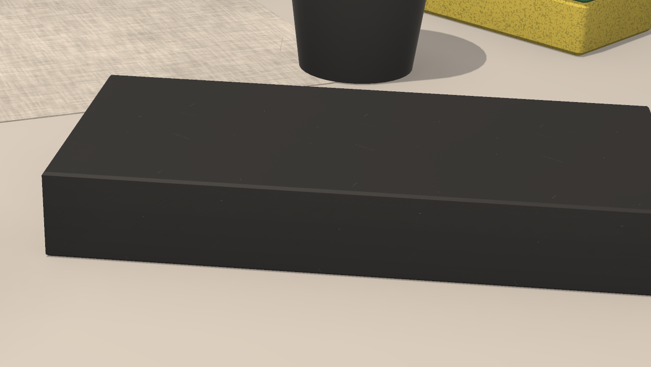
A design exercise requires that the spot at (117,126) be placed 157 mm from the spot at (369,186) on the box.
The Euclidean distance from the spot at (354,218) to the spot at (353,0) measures 163 mm.
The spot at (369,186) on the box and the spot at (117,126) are 87 mm apart.
